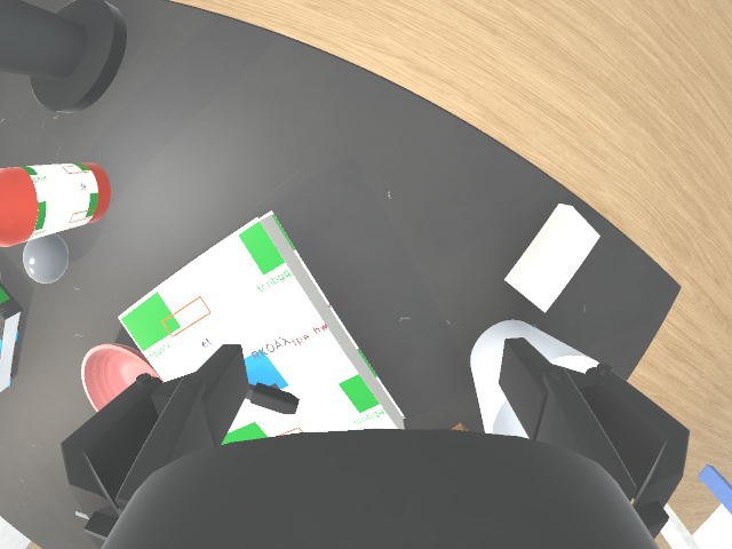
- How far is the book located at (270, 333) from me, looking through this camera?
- Depth: 8.1 in.
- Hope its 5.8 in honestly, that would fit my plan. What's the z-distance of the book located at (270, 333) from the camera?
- Roughly 8.1 in.
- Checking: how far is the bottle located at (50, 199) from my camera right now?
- Looks like 5.9 in.
